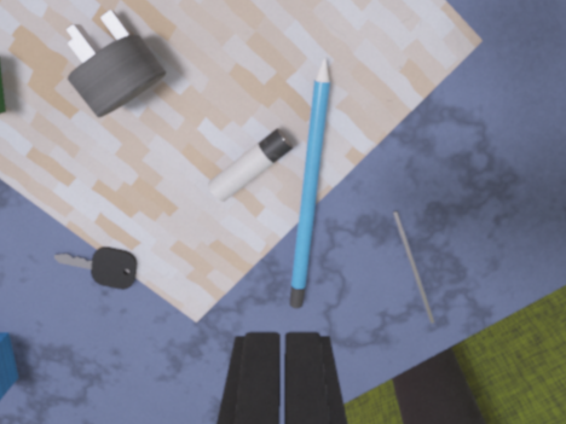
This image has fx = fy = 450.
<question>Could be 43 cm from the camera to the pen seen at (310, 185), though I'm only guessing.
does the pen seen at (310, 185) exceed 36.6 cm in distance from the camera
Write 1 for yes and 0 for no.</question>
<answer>0</answer>
